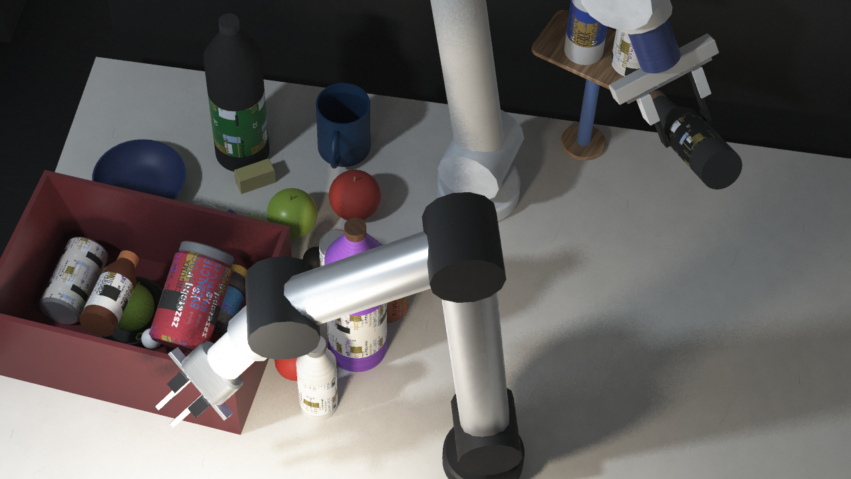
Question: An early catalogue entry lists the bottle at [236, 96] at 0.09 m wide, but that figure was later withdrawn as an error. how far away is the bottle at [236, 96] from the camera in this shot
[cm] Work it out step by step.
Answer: Actual span ≈ 8.5 cm
Edges: (208, 95), (264, 88)
Apparent span = √((264 - 208)² + (95 - 88)²) = 56 px
Focal length ≈ 1670 px
Distance = focal length × actual span / apparent span = 1670 × 8.5 / 56 = 253.5 cm
